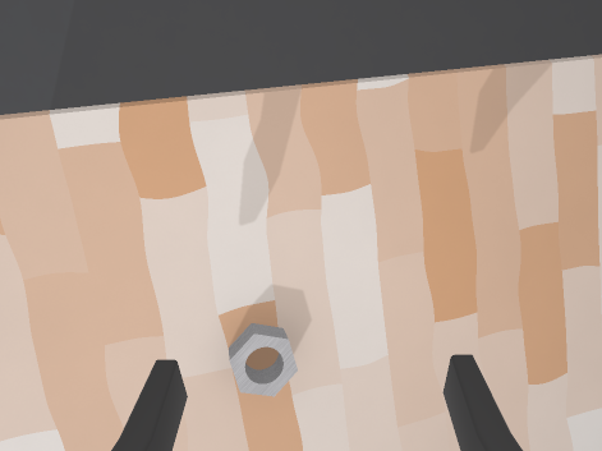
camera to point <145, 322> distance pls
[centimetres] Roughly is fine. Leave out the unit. 18
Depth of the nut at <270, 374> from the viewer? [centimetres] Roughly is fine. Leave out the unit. 19
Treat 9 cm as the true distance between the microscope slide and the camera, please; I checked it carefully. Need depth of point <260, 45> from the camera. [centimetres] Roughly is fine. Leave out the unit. 83
